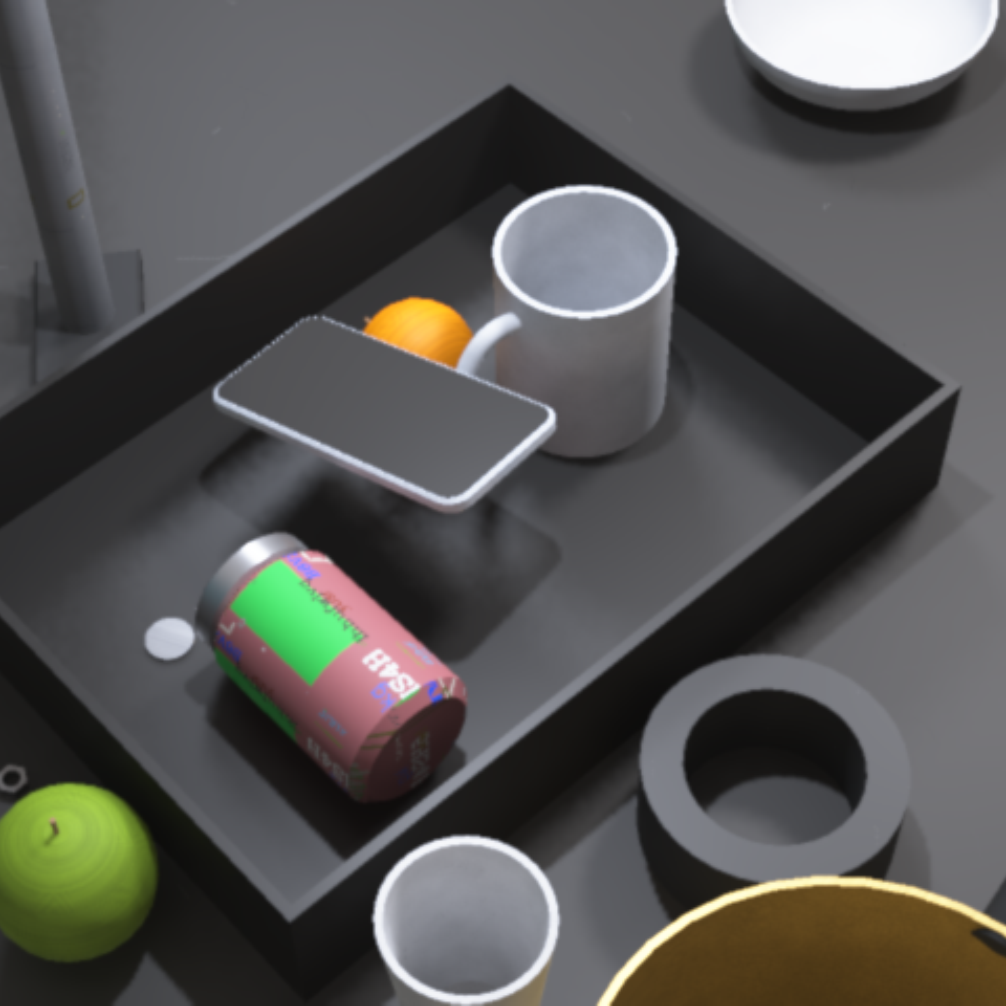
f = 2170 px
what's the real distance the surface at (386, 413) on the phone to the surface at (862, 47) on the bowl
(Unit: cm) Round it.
~43 cm
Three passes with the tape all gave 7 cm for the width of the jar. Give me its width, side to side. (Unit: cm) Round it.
7 cm
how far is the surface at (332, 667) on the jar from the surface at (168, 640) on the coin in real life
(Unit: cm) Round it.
Straight line: 13 cm.
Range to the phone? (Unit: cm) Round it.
Depth: 105 cm.
